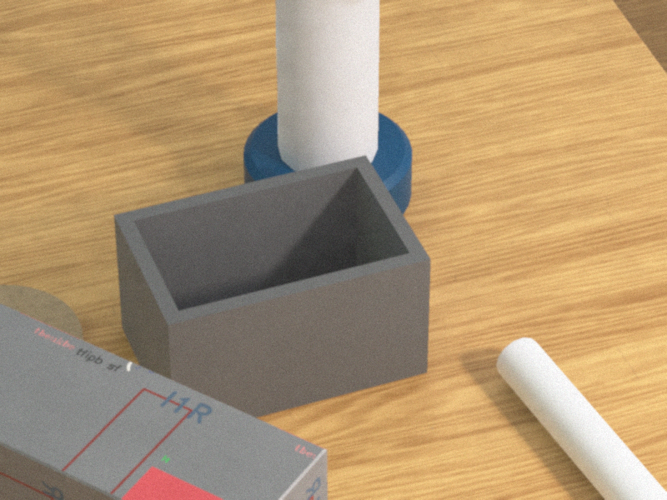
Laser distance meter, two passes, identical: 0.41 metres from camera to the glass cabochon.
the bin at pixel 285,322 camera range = 1.3 metres.
